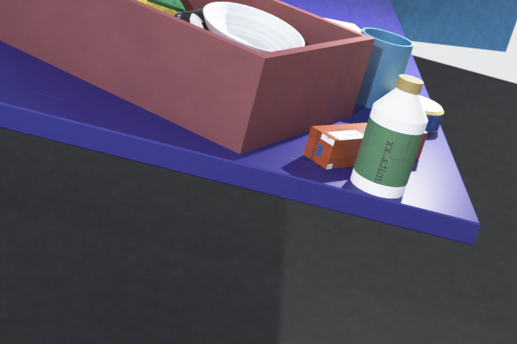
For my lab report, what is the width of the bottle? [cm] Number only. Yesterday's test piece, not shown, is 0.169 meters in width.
6.6
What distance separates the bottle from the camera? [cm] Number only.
106.3
